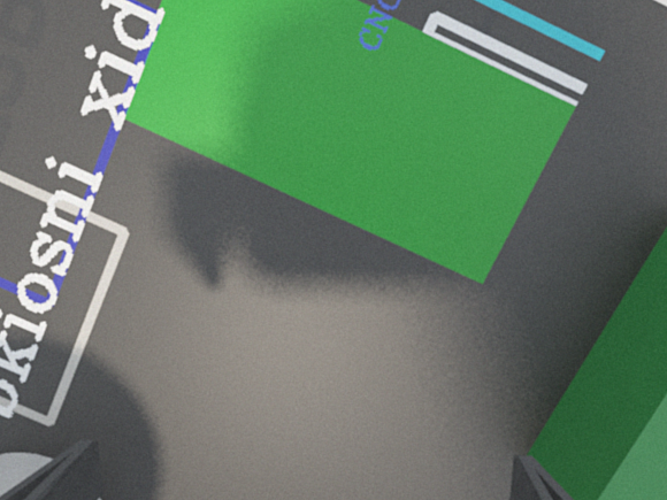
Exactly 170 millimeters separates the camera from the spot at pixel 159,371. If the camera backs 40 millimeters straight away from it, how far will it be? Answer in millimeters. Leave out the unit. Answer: 210
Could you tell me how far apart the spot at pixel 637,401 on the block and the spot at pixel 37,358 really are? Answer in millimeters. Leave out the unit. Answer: 176
